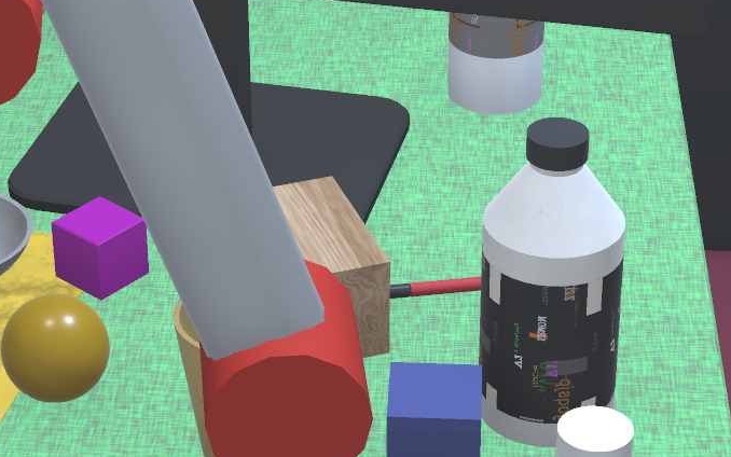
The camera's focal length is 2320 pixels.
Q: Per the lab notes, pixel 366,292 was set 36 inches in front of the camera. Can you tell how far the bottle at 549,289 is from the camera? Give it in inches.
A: 33.2 inches
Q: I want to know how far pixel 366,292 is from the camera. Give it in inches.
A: 36 inches
